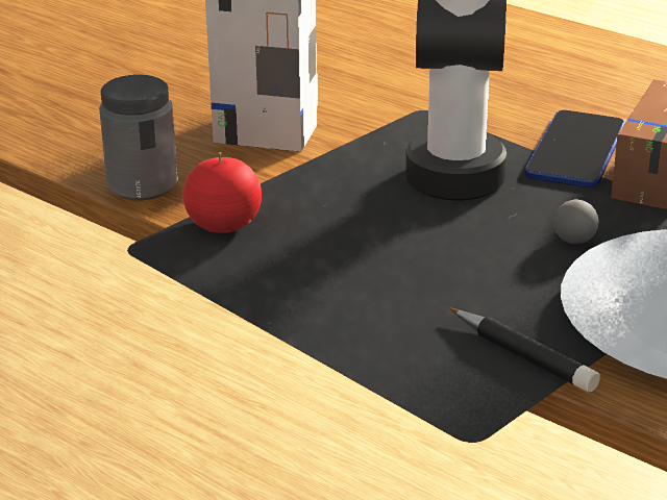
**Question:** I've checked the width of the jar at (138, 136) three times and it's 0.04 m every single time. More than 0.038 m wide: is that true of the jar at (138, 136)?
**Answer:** Yes

